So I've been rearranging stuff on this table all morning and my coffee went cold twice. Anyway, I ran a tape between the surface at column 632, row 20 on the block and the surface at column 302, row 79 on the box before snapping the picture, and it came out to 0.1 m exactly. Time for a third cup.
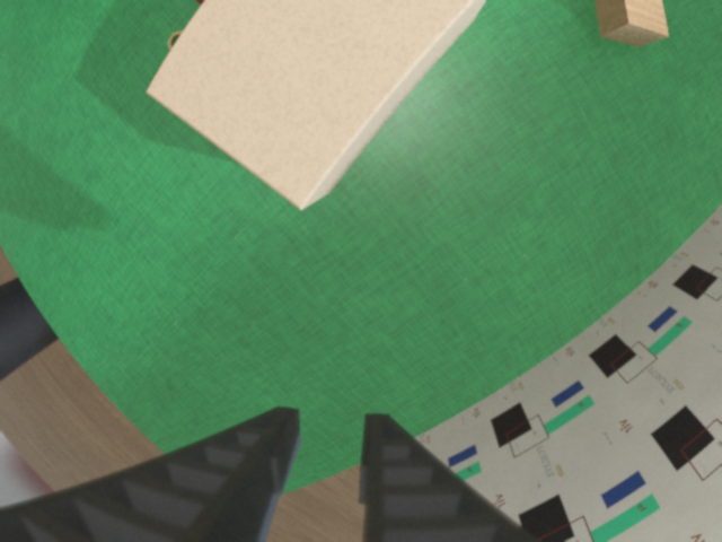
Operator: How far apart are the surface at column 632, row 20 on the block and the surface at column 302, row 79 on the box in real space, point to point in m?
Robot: 0.1 m
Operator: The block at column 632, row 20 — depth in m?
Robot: about 0.06 m
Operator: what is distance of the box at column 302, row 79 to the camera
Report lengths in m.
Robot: about 0.06 m
